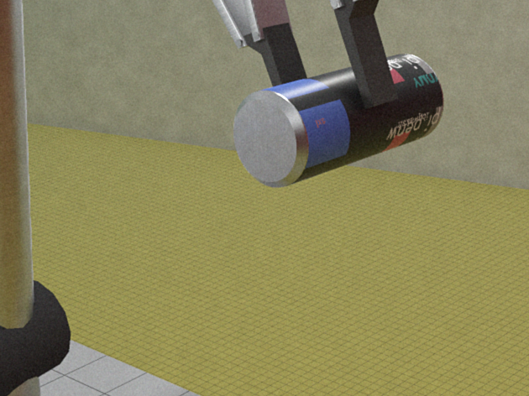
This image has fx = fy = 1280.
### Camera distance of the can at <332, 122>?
68.5 cm

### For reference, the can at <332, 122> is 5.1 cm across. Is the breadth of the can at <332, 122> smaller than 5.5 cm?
yes

